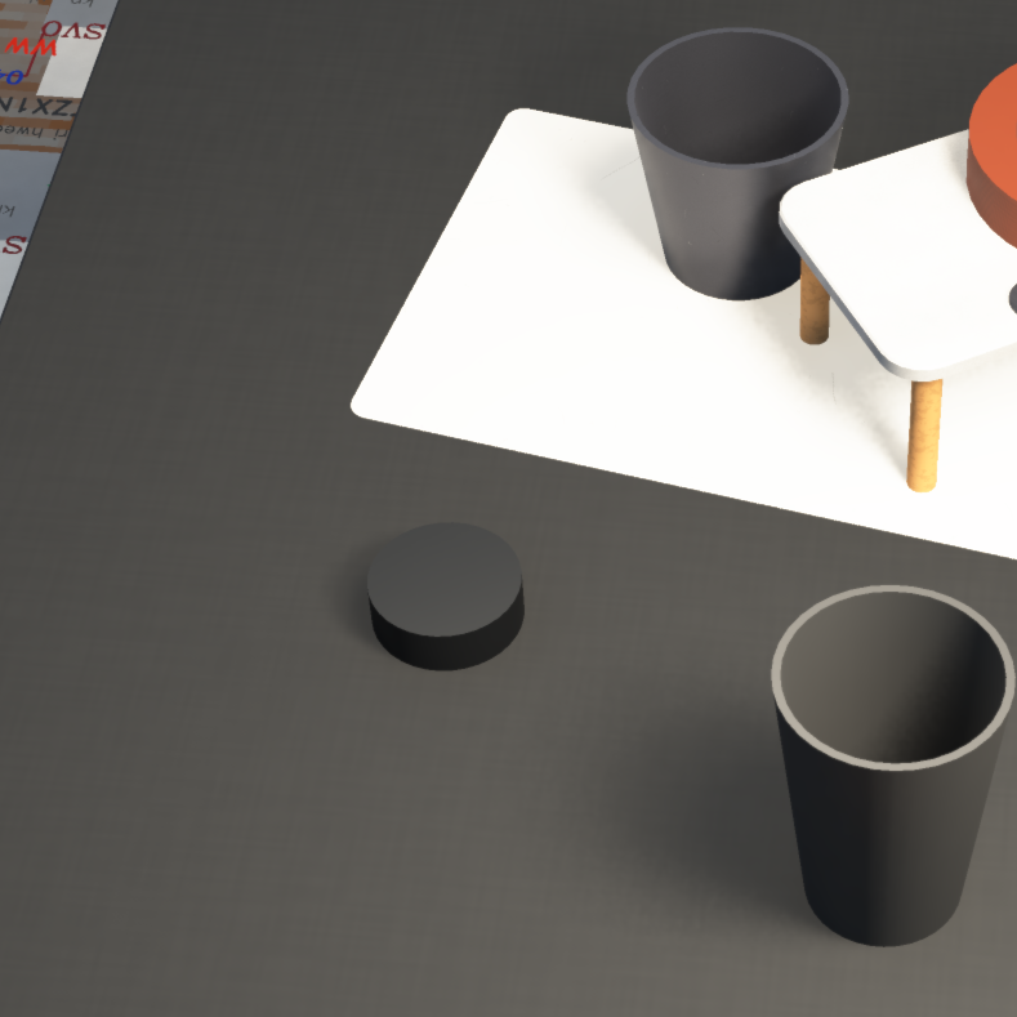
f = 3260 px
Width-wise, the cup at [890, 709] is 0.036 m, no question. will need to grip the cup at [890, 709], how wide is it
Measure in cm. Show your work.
Actual span = 3.6 cm (from the question)
So the width is 3.6 cm.
